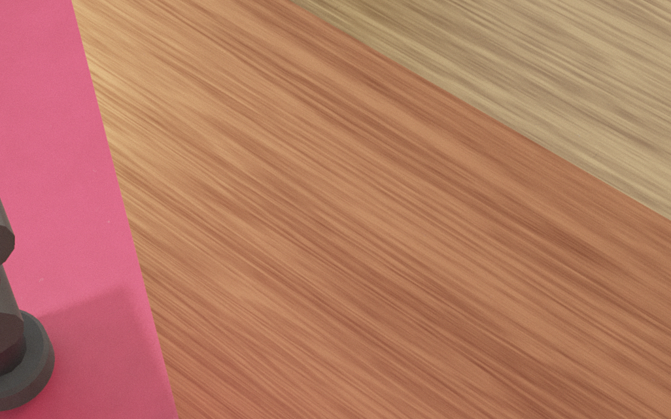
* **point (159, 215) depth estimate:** 24 inches.
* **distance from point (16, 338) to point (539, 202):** 24 inches.
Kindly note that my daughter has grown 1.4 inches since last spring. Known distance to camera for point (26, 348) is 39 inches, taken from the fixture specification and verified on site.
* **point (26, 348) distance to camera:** 39 inches.
